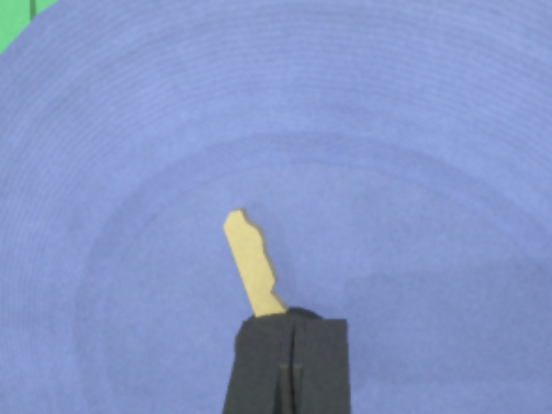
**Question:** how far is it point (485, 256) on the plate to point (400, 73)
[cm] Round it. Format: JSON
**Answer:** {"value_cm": 4}

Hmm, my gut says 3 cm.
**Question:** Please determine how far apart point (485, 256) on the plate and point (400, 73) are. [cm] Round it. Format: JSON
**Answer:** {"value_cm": 4}

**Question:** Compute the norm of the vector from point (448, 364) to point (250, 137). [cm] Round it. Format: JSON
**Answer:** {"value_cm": 7}

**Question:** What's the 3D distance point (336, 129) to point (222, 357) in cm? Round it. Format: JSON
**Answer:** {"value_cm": 7}

